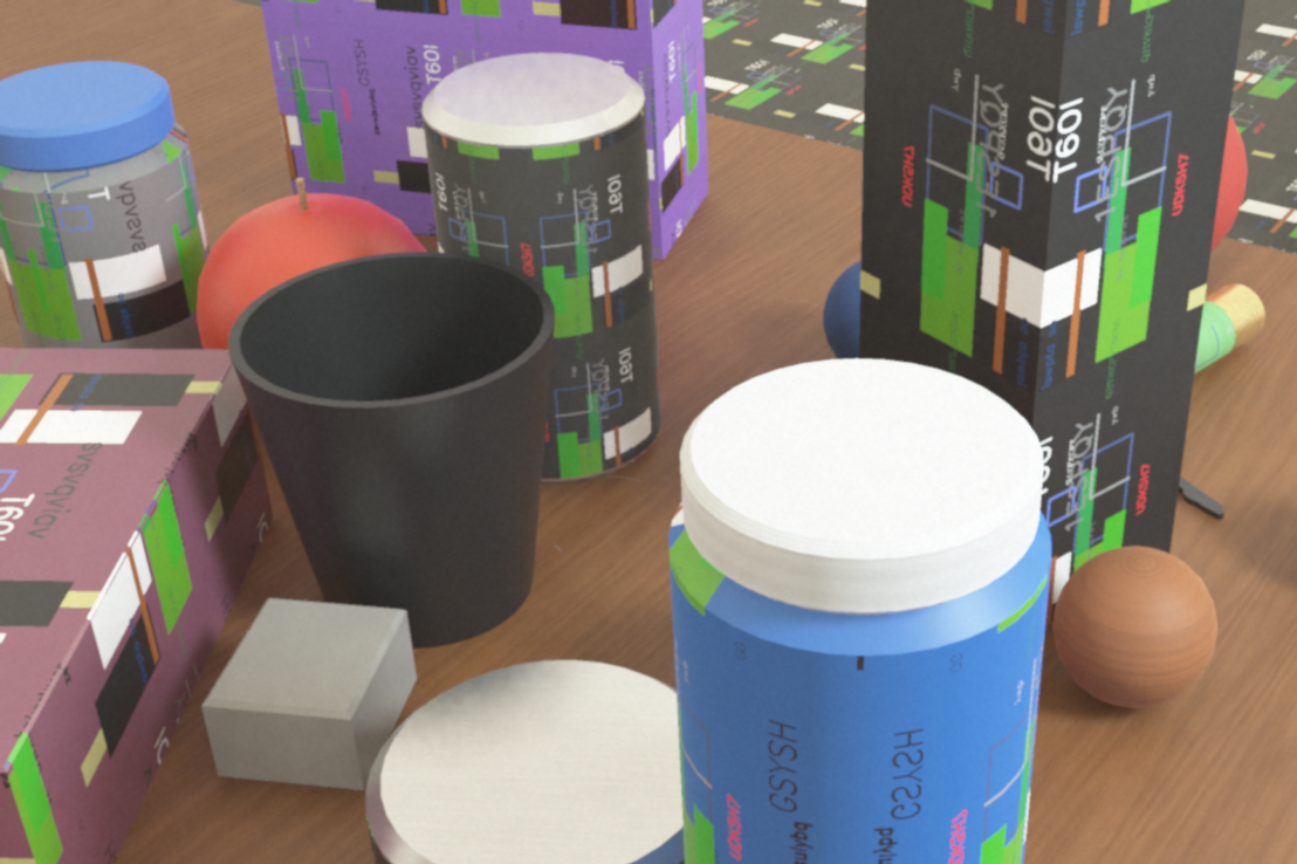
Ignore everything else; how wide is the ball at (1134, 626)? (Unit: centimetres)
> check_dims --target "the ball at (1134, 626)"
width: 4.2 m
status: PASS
It looks closer to 4.2cm, so I'd double-check that 4.2 m.
